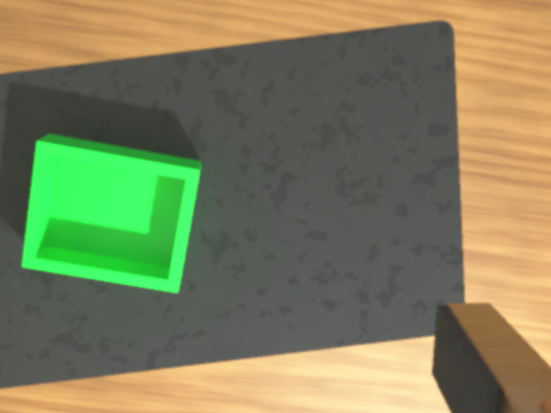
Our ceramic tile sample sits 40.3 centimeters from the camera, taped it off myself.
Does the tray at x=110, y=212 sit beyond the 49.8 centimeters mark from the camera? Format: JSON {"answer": false}
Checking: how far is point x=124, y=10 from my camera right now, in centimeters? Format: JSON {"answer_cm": 36.5}
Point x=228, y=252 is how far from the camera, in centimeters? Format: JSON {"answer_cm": 41.3}
